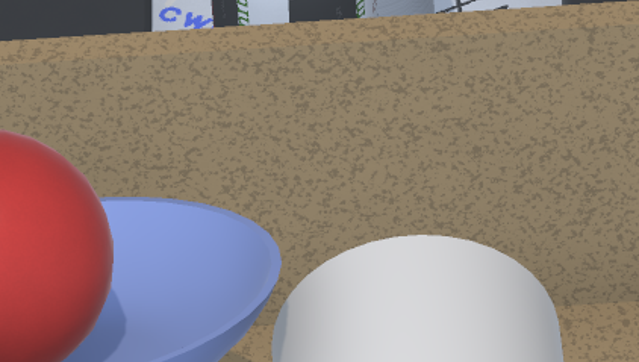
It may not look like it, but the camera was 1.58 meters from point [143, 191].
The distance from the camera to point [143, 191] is 1.58 meters.
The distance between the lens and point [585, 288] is 1.62 meters.
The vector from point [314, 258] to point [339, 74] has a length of 0.09 meters.
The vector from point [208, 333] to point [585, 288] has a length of 0.19 meters.
